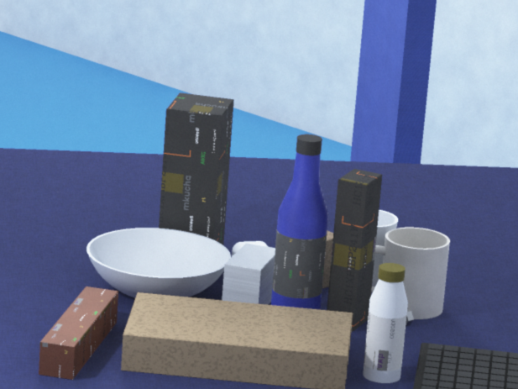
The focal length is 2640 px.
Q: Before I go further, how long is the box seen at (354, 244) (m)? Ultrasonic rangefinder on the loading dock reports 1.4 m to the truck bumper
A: Approx. 0.17 m.
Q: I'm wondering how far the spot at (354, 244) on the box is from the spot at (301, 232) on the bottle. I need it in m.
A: Approx. 0.07 m.
